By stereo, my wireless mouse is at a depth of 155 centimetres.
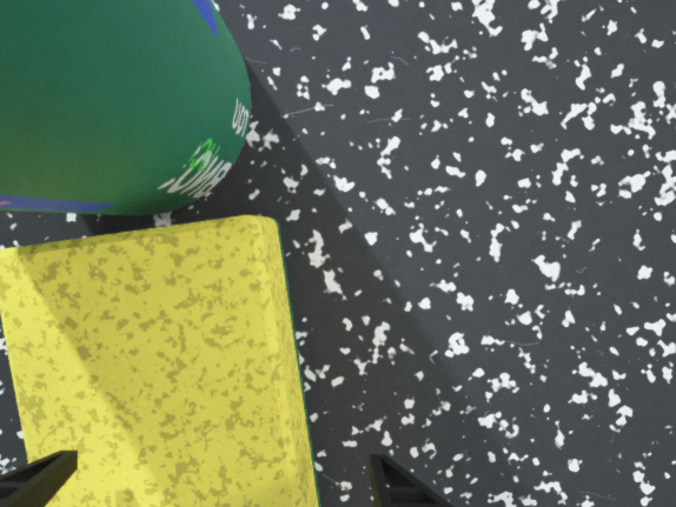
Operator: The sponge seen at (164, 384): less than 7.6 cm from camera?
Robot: no
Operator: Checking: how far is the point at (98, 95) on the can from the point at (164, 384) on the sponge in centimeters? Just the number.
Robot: 7.1
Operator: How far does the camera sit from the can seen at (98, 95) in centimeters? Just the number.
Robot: 6.7
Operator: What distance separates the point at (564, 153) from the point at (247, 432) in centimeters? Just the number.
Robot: 12
